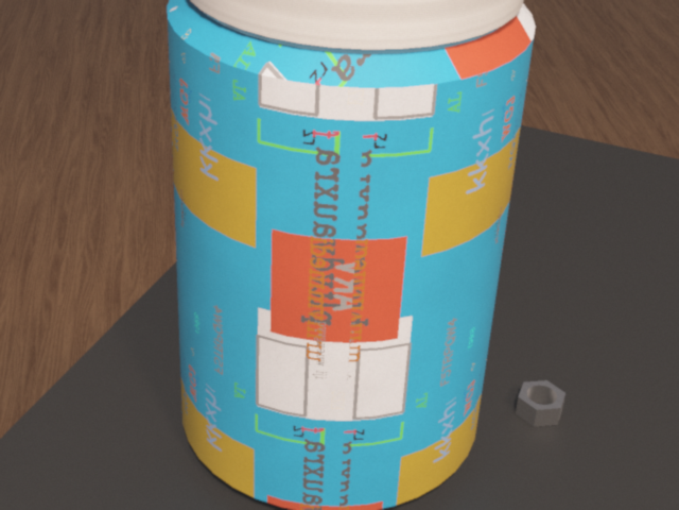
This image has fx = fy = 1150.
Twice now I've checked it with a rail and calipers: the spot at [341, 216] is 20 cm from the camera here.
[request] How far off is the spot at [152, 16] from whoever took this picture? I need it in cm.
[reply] 149 cm
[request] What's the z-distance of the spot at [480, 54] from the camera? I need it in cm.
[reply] 19 cm
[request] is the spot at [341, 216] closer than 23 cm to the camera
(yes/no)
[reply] yes
